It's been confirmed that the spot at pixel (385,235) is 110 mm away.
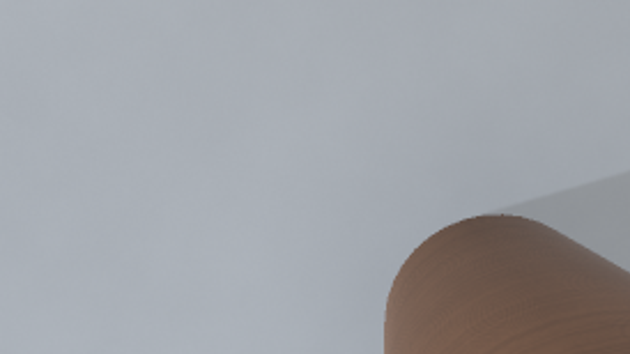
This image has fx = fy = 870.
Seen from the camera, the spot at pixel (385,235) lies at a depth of 110 mm.
